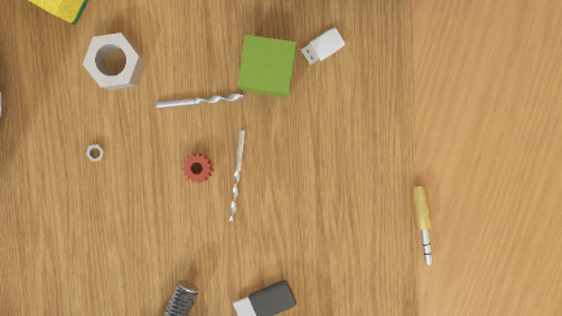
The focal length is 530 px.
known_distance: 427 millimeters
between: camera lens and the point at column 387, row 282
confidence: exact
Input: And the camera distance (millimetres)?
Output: 427 millimeters
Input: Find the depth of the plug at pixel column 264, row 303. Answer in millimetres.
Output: 420 millimeters
